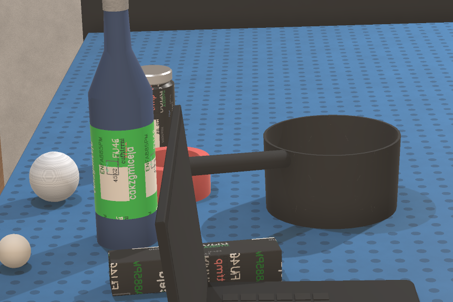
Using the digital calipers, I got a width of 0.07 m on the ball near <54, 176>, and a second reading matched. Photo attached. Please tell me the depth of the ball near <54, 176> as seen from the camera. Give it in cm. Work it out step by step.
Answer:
Physical size ≈ 7.0 cm, as given
Endpoints: (36, 159), (71, 194)
Apparent size = sqrt((71 - 36)^2 + (194 - 159)^2) = 49 px
Focal length ≈ 1250 px
Depth = focal length * physical size / apparent size = 1250 * 7.0 / 49 = 178.6 cm
